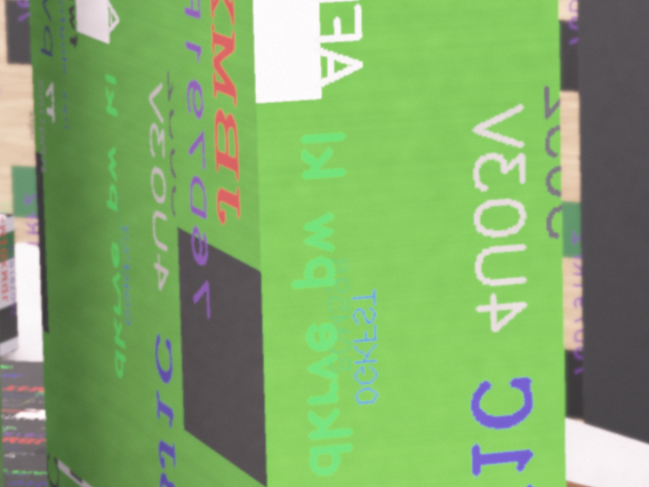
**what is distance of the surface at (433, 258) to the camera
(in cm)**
71

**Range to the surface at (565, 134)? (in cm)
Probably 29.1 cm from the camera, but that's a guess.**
347.6

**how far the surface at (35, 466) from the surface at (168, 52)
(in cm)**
24

